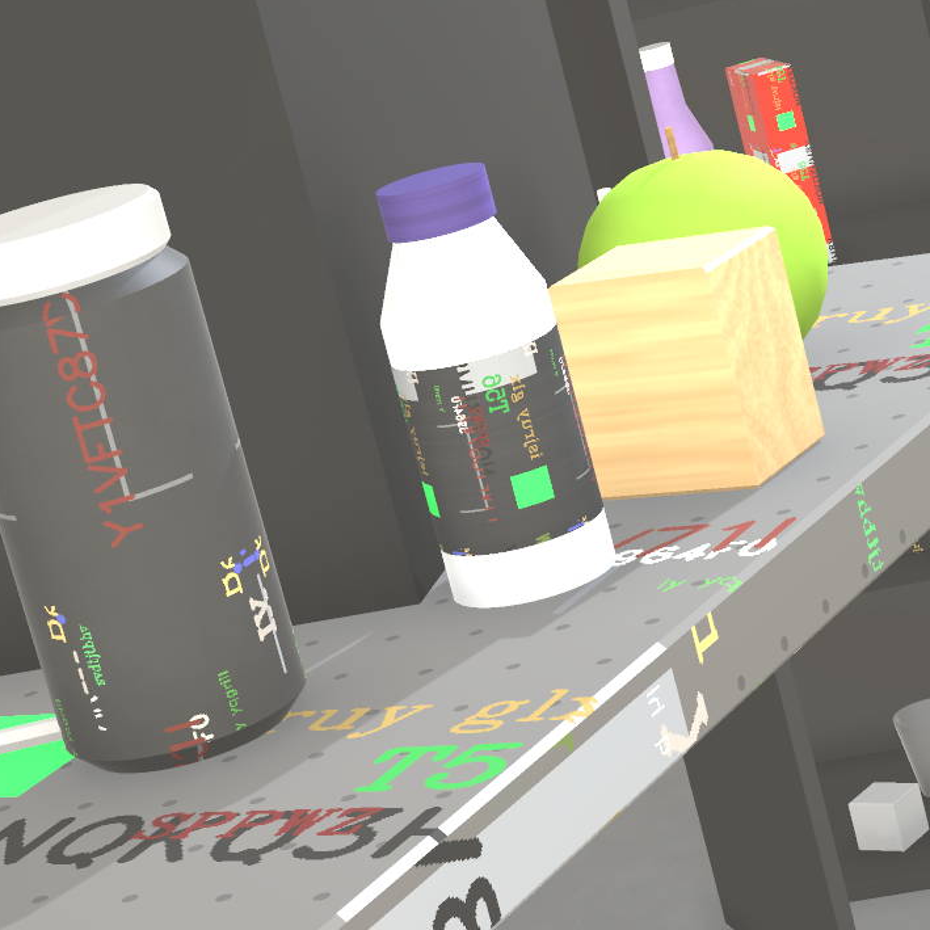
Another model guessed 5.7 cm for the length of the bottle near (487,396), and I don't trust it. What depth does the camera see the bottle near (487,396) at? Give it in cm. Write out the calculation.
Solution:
Actual span ≈ 11.8 cm
Edge pixels: (427, 170), (540, 598)
Span in the image = √((540 - 427)² + (598 - 170)²) = 443 px
Focal length ≈ 3340 px
Distance from the camera = focal length · actual span / span in the image = 3340 · 11.8 / 443 = 89.0 cm
